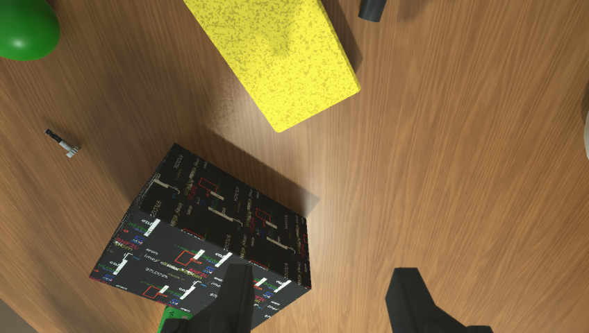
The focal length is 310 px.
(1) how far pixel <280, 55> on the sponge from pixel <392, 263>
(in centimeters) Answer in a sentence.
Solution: Measured point to point, pixel <280, 55> on the sponge and pixel <392, 263> are 27.8cm apart.
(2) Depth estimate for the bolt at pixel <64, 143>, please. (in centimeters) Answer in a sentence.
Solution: The z-distance from the camera to the bolt at pixel <64, 143> is 24.8cm.
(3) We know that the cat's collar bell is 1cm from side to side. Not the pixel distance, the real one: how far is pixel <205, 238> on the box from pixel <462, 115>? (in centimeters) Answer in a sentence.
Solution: The 3D distance between pixel <205, 238> on the box and pixel <462, 115> comes to 21.9cm.
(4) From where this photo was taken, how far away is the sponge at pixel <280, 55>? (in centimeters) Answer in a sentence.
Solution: The camera sees the sponge at pixel <280, 55> at a depth of 19.3cm.
